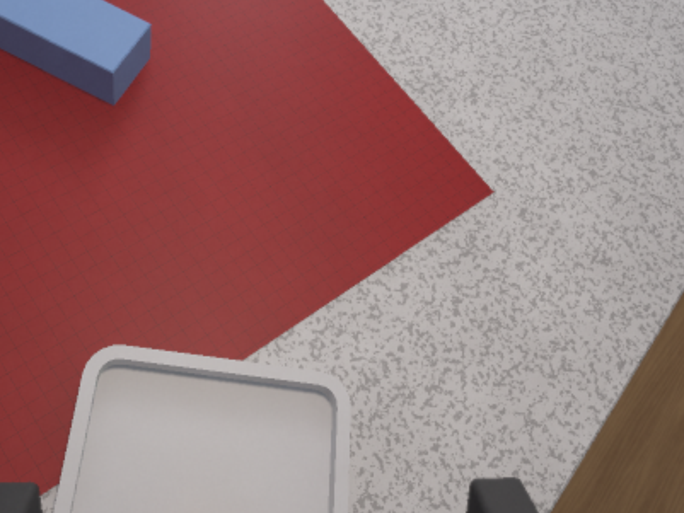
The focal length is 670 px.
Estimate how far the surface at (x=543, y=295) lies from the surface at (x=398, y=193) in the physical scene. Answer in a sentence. The Euclidean distance from the surface at (x=398, y=193) to the surface at (x=543, y=295) measures 104 millimetres.
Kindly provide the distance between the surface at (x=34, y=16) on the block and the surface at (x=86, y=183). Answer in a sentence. In the real scene, the surface at (x=34, y=16) on the block and the surface at (x=86, y=183) are separated by 100 millimetres, point to point.
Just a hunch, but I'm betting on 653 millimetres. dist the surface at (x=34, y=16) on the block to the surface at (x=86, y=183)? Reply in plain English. Straight-line distance, the surface at (x=34, y=16) on the block to the surface at (x=86, y=183): 100 millimetres.
